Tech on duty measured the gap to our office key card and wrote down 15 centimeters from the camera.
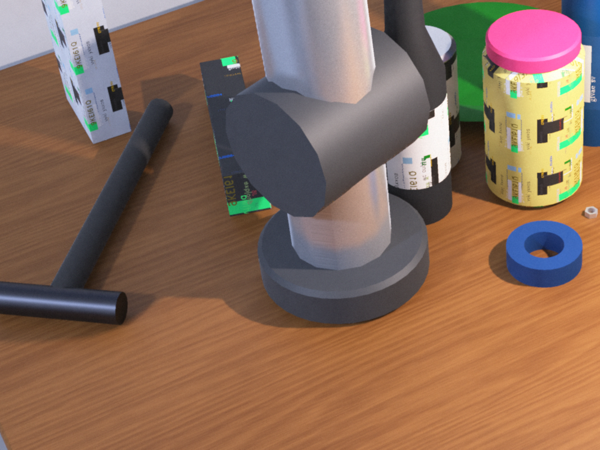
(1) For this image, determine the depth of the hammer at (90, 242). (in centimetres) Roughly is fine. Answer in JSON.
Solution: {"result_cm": 119}
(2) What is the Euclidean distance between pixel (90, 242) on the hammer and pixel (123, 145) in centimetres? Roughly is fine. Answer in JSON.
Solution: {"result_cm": 17}
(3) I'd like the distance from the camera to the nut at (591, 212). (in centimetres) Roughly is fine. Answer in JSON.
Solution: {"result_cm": 119}
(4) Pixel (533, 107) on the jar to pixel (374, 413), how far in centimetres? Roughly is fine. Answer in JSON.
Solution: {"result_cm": 28}
